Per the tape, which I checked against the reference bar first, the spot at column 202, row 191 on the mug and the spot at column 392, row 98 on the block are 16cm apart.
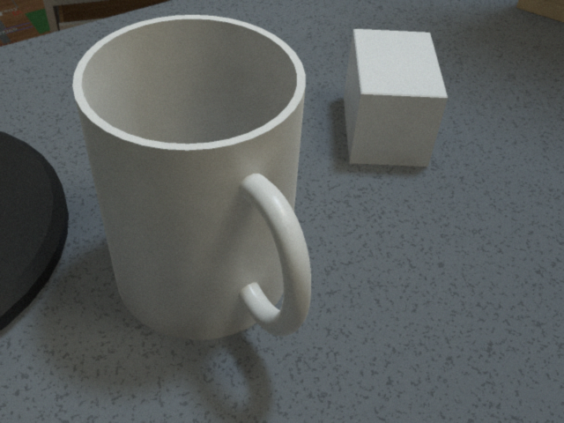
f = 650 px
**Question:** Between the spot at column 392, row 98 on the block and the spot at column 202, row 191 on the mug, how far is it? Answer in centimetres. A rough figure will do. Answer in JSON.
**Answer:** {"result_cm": 16}

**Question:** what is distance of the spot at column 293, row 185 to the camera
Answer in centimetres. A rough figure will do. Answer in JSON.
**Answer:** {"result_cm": 27}

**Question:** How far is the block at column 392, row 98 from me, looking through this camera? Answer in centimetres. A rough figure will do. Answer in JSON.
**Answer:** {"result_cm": 35}

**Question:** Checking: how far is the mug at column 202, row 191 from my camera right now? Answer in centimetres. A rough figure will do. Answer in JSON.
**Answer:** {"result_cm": 23}

